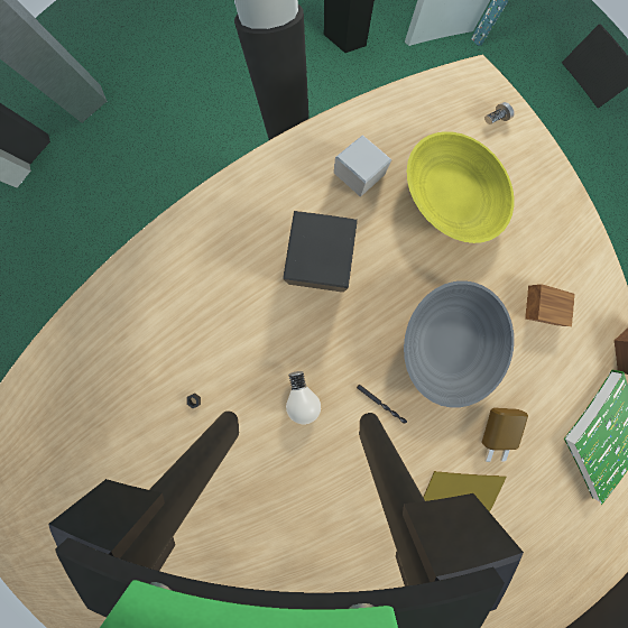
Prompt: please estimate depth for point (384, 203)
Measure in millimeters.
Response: 277

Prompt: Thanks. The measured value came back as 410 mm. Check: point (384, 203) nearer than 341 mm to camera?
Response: No.

